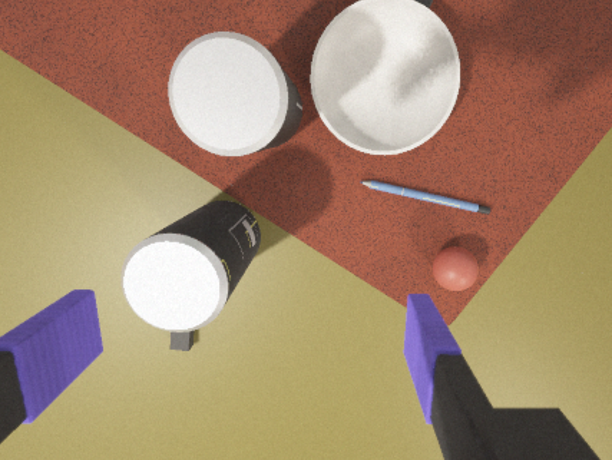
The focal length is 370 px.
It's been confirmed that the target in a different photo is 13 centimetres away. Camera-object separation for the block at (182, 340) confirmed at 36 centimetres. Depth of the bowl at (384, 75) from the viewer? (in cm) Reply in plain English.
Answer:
The distance between the lens and the bowl at (384, 75) is 29.6 centimetres.
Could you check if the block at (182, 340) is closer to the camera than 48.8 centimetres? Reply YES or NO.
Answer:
YES
